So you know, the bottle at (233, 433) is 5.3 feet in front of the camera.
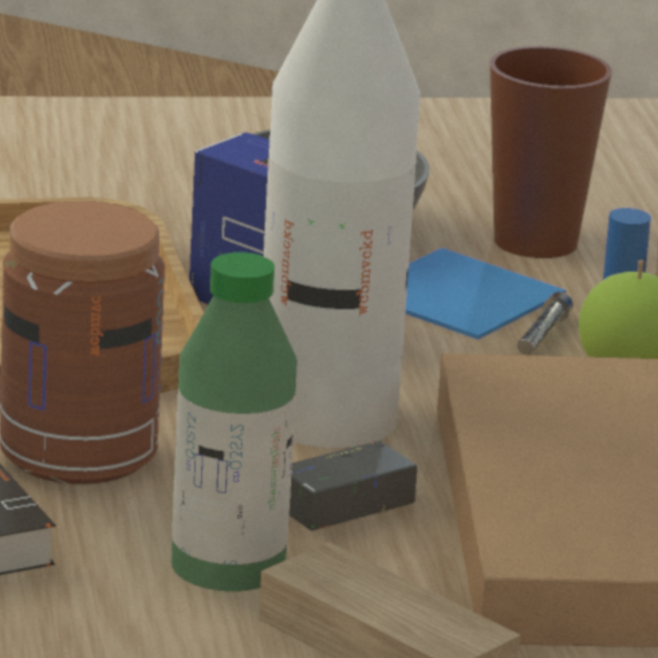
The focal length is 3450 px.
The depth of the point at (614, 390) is 5.9 feet.
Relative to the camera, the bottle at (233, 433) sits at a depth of 5.3 feet.
